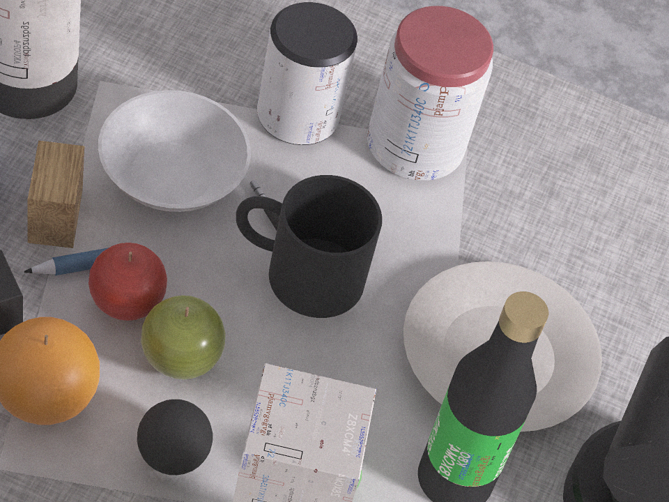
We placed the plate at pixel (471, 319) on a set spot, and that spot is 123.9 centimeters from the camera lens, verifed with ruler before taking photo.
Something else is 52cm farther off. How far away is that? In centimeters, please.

175.9cm

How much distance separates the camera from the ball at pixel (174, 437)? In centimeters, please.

about 109.5cm

